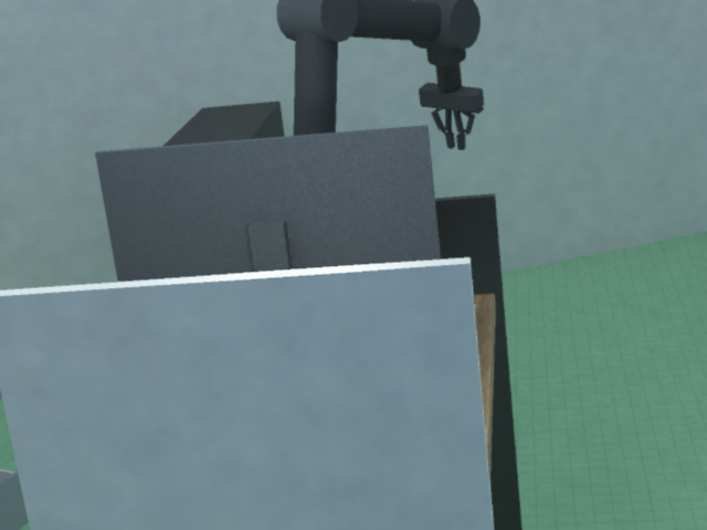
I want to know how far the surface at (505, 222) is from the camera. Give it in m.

4.95 metres.

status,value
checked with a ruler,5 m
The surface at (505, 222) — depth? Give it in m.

5 metres.

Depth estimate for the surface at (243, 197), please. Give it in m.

2.04 metres.

